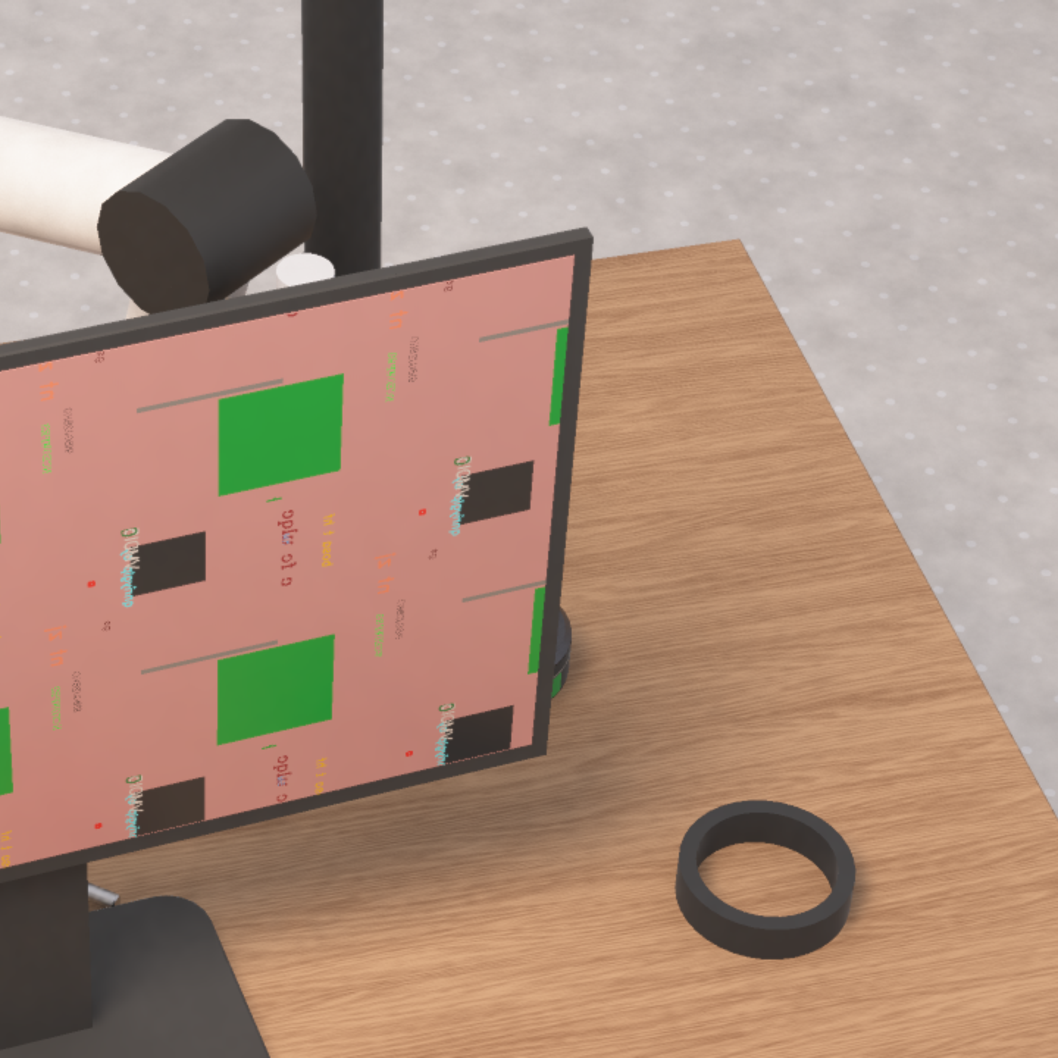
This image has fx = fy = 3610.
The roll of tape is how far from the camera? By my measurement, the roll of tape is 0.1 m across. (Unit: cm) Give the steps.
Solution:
True size: about 10.0 cm (from the question)
Opposite edges: (678, 868), (853, 891)
Size in the image = sqrt((853 - 678)^2 + (891 - 868)^2) = 177 px
Distance = focal length * true size / size in the image = 3610 * 10.0 / 177 = 204.0 cm
